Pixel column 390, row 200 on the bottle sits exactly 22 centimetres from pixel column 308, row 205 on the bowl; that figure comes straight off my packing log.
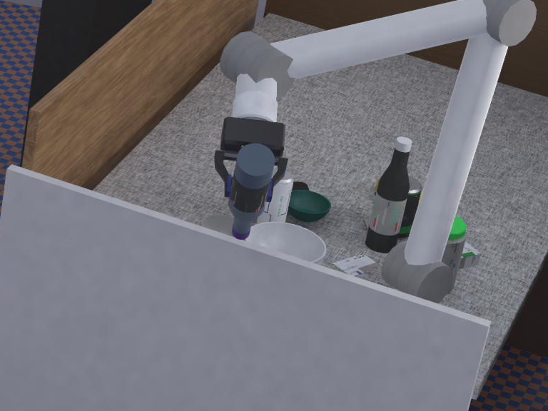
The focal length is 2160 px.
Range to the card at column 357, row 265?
That's 418 centimetres.
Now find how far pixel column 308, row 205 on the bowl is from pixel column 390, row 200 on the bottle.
It's 22 centimetres.
